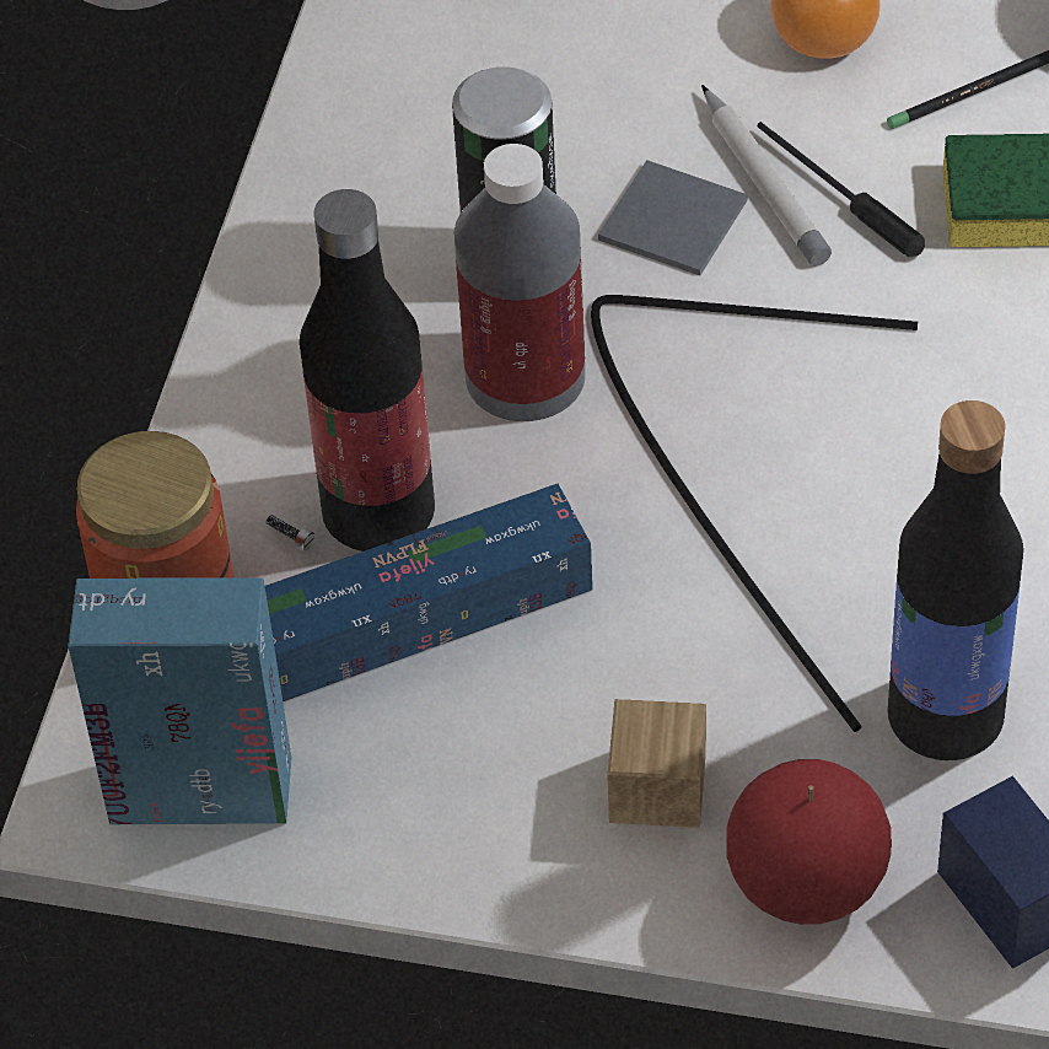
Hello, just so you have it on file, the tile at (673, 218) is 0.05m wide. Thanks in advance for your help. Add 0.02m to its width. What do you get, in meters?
That would be 0.07m.
